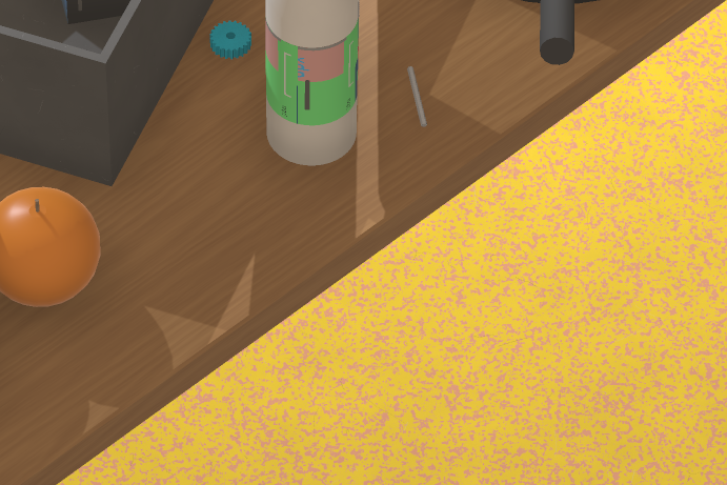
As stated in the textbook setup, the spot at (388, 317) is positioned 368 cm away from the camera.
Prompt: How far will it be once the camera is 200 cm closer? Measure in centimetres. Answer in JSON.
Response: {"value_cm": 168}

